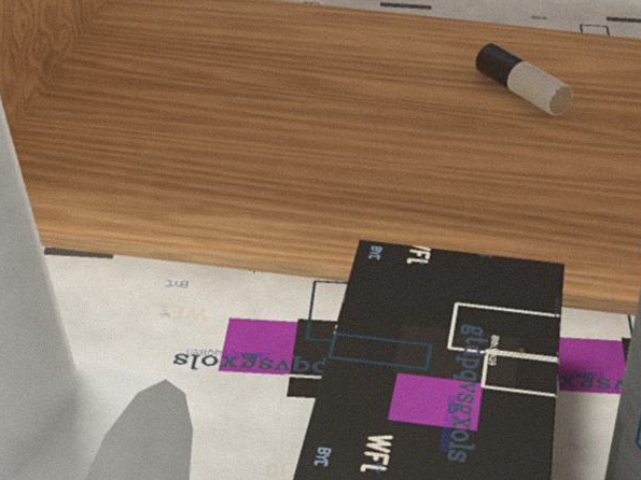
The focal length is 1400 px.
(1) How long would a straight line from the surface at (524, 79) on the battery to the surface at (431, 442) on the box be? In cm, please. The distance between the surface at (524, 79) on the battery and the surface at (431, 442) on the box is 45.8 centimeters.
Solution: 45.8 cm.
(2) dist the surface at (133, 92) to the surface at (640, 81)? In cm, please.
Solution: Approximately 39.3 cm.
